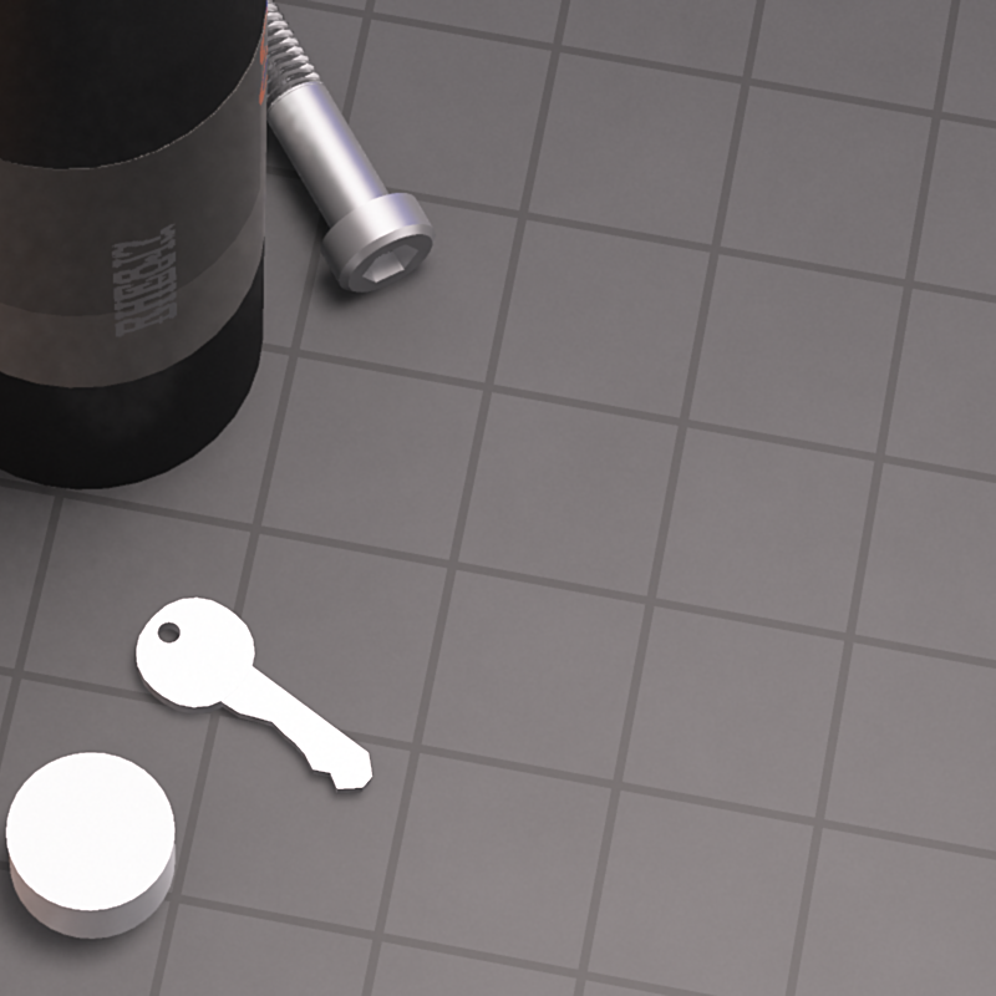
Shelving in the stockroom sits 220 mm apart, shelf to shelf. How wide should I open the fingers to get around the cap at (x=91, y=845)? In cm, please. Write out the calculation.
Depth ≈ 87.0 cm
Opposite edges: (8, 849), (174, 842)
Size in pixels = √((174 − 8)² + (849 − 842)²) = 166 px
Focal length ≈ 5410 px
True size = depth × size in pixels ÷ focal length = 87.0 × 166 ÷ 5410 = 2.7 cm
